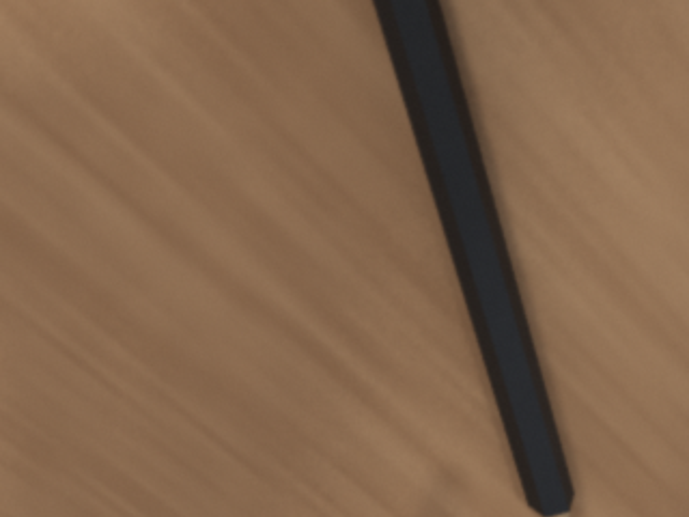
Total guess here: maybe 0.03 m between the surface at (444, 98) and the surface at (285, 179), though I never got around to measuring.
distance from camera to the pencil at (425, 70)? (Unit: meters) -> 0.13 m
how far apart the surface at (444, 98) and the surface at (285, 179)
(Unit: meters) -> 0.026 m
